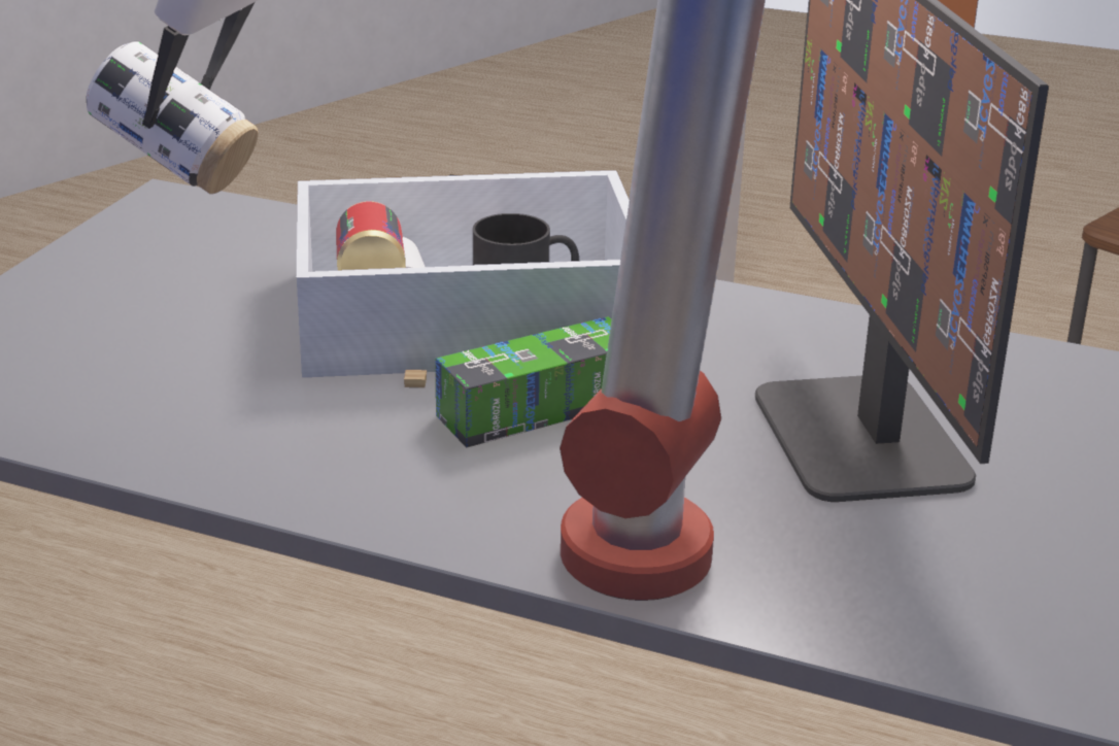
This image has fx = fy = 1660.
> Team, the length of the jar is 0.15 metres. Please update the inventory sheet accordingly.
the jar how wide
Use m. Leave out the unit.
0.08
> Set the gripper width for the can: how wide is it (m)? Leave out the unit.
0.07
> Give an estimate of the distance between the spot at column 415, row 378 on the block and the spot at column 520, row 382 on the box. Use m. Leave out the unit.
0.14
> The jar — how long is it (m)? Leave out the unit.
0.15
